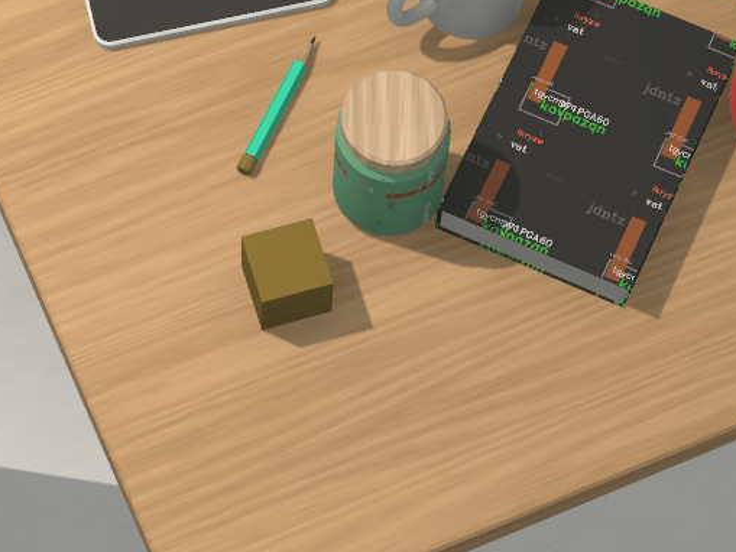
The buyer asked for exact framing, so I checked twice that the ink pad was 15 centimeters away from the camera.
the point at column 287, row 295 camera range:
182 centimeters.
